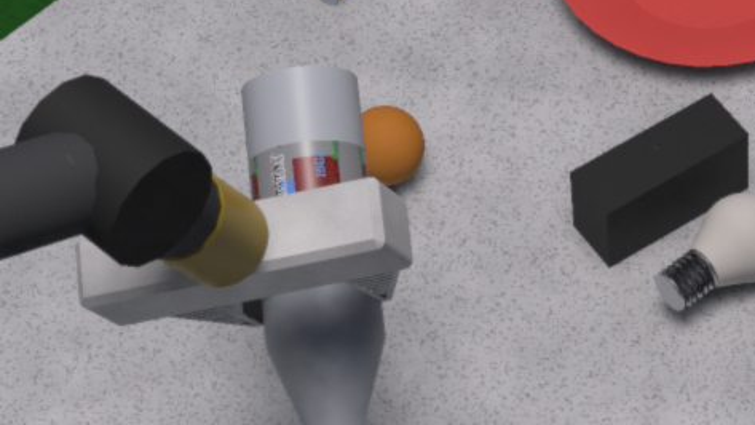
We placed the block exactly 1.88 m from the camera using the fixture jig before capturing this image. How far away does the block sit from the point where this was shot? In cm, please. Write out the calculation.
Distance ~ 188.0 cm (from the question)
No estimate is needed, so the answer is 188.0 cm.
